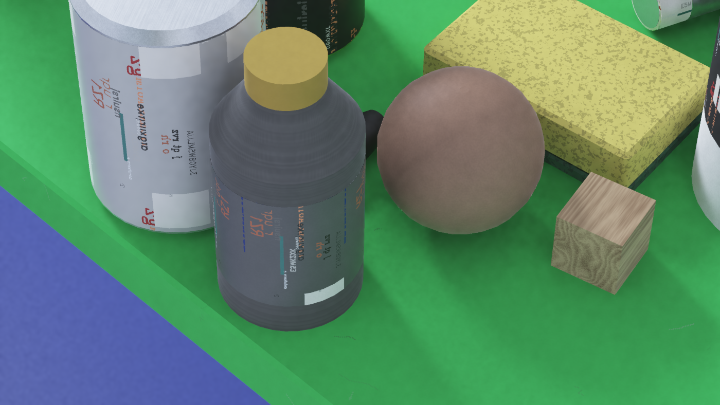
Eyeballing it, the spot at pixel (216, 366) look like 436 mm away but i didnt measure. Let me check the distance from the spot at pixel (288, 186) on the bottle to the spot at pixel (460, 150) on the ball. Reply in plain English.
The segment joining the spot at pixel (288, 186) on the bottle and the spot at pixel (460, 150) on the ball has a length of 81 mm.
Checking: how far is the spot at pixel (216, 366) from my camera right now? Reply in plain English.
Relative to the camera, the spot at pixel (216, 366) sits at a depth of 1785 mm.
